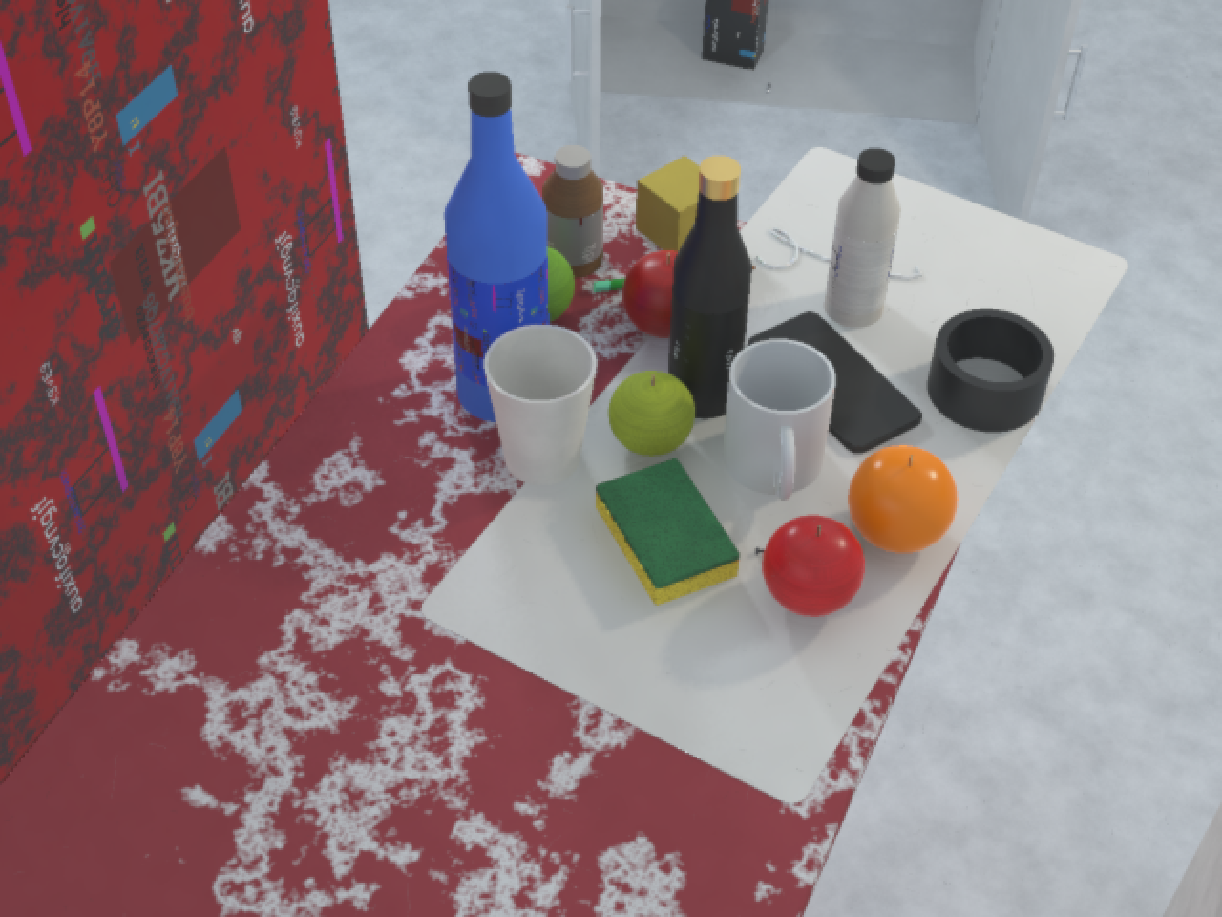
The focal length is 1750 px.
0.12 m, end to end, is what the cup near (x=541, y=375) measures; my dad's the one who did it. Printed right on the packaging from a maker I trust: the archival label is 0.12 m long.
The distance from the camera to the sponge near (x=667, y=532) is 1.27 m.
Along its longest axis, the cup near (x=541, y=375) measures 0.12 m.
